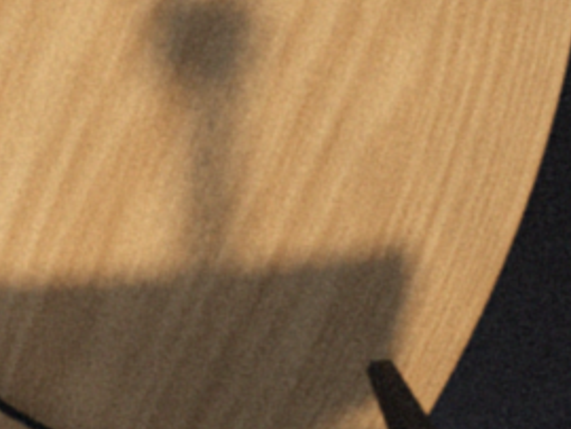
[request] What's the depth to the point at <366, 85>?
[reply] 176 millimeters
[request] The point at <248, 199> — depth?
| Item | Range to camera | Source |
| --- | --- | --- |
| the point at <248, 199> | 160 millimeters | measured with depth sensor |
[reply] 160 millimeters
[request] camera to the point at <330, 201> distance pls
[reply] 174 millimeters
